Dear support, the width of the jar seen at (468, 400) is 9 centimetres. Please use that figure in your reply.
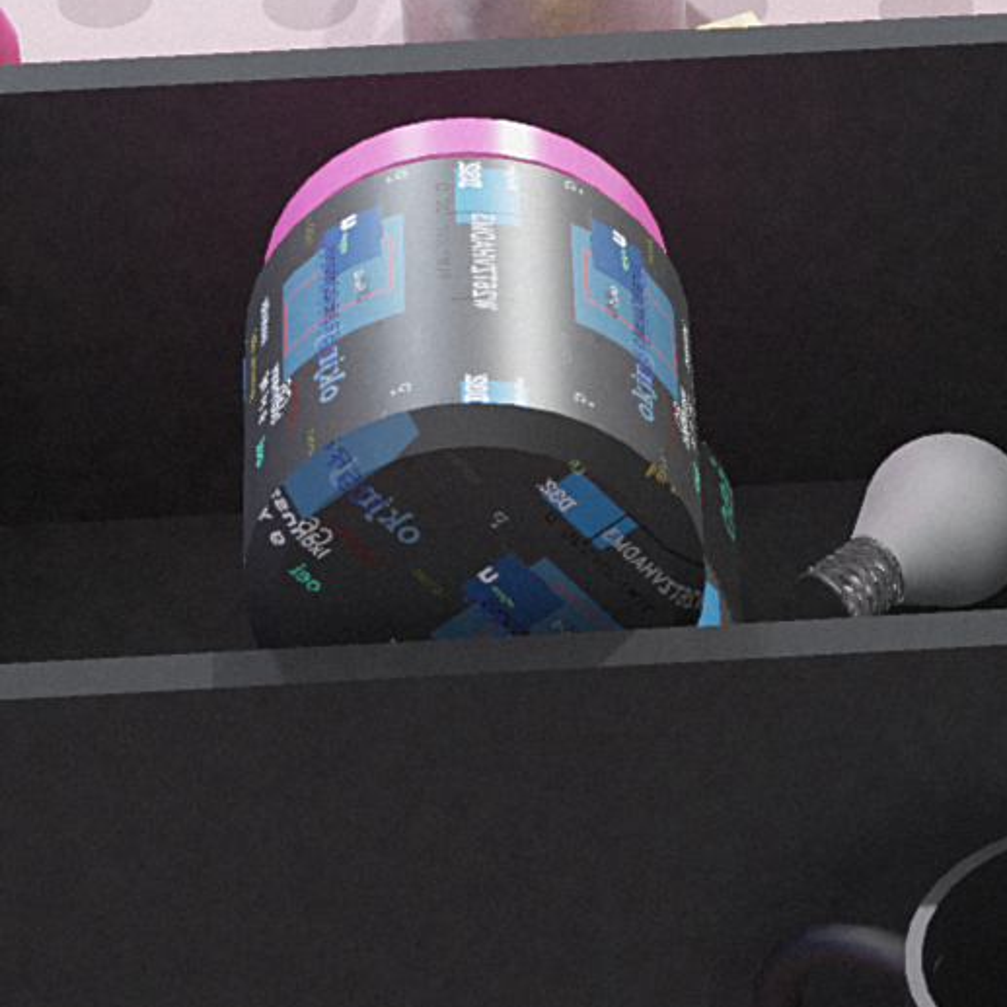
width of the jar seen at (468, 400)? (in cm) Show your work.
True size ~ 9.0 cm (as stated)
There's nothing to calculate: the width is 9.0 cm.
